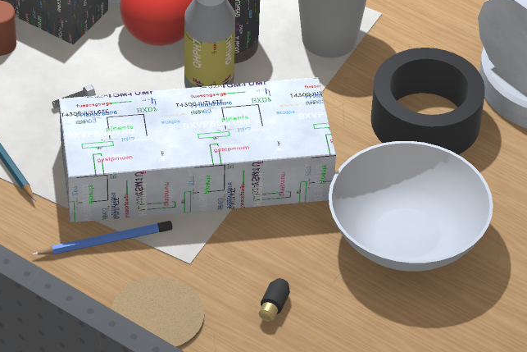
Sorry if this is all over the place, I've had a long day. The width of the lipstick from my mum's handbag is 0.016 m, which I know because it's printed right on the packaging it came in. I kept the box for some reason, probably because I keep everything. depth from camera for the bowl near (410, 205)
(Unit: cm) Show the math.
Real span ≈ 15.0 cm
Opposite edges: (329, 206), (492, 206)
Apparent span = 492 - 329 = 163 px
Focal length ≈ 2430 px
Distance from the camera = focal length * real span / apparent span = 2430 * 15.0 / 163 = 223.6 cm
